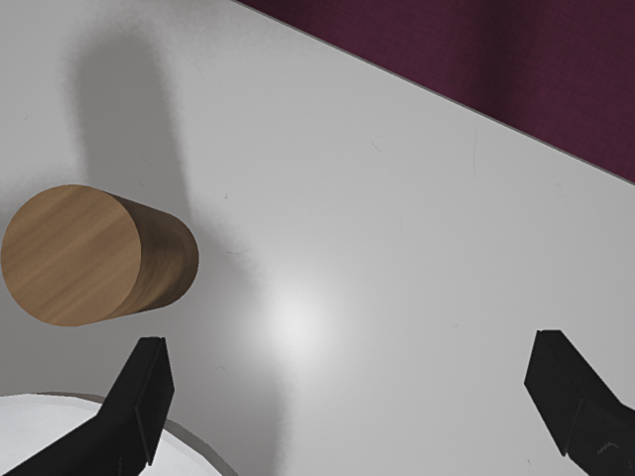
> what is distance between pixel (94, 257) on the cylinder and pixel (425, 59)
114cm.
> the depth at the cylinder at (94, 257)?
17cm.
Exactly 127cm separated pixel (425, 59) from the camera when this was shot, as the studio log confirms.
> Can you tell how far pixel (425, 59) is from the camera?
127cm.
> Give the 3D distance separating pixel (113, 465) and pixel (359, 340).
17cm.
